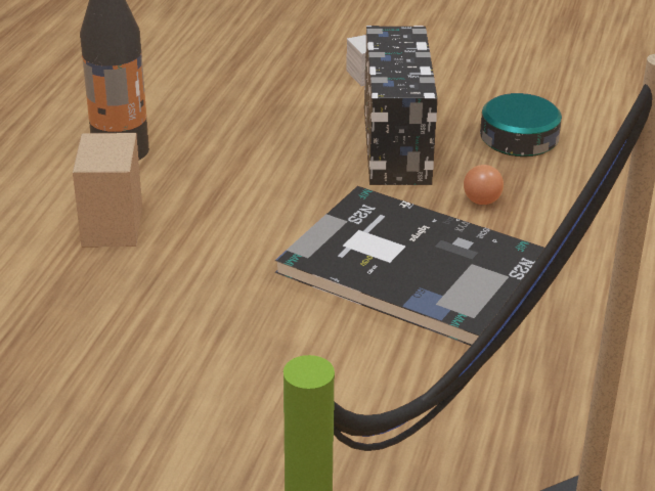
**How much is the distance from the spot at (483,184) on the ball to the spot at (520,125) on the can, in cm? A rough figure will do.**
12

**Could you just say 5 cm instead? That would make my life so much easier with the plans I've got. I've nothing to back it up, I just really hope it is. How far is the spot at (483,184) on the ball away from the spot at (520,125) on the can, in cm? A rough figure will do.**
12

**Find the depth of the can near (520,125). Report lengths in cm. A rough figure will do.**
139

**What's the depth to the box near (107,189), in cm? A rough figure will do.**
122

